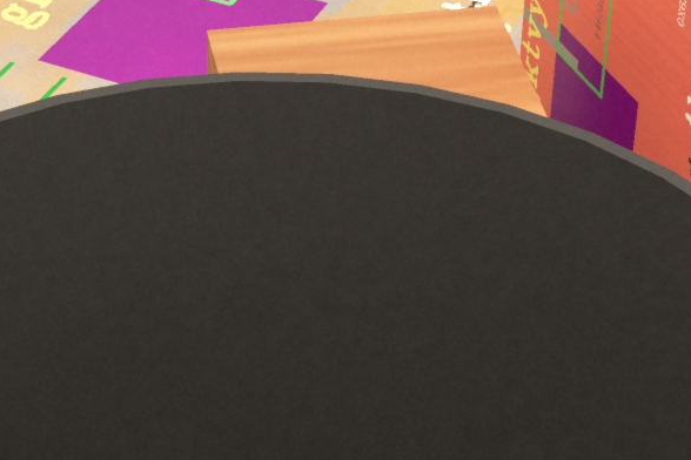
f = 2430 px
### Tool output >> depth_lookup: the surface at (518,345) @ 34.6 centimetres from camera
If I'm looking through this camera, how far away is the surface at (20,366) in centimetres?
34.6 centimetres.

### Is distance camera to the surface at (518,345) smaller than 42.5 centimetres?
Yes.

